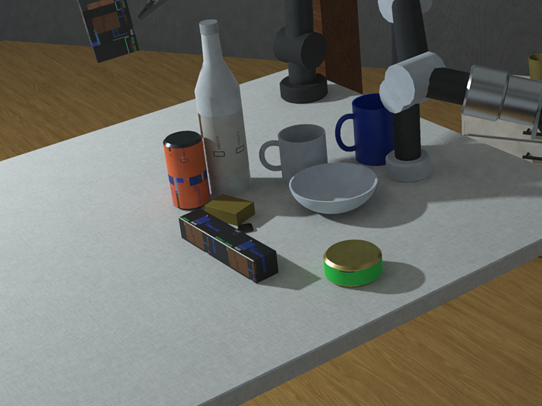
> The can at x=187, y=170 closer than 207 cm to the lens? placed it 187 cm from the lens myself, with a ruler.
yes
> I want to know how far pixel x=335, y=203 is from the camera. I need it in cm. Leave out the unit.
178
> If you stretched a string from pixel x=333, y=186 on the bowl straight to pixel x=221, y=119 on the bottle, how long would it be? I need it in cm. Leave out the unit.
26
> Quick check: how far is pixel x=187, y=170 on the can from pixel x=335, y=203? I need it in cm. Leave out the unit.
30
